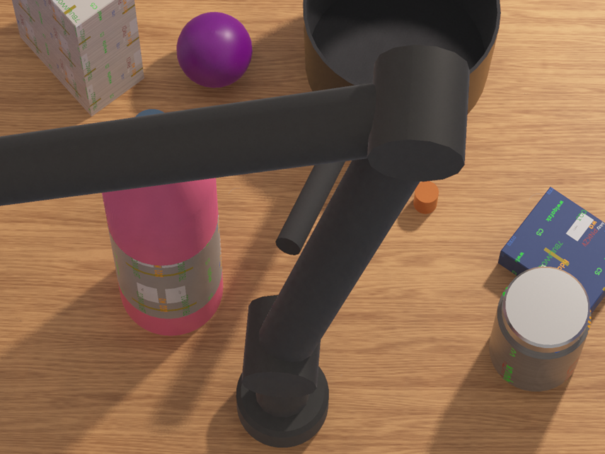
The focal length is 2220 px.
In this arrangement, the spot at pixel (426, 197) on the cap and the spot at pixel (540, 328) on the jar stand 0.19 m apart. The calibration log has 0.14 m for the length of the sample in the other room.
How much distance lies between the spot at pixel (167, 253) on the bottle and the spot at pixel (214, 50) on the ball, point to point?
About 0.27 m.
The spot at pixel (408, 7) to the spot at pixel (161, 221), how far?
About 0.44 m.
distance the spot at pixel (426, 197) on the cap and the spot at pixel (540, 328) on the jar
0.19 m.
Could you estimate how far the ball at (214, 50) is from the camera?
About 1.92 m.
